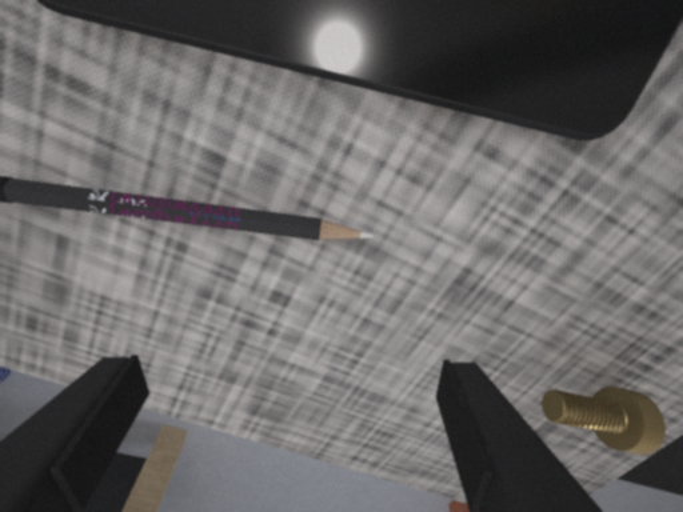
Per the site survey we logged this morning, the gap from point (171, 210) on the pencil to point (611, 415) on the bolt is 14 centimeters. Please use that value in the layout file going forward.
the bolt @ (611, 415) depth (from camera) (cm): 11.1
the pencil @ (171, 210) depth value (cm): 8.4
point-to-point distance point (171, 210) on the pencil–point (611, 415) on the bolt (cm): 14
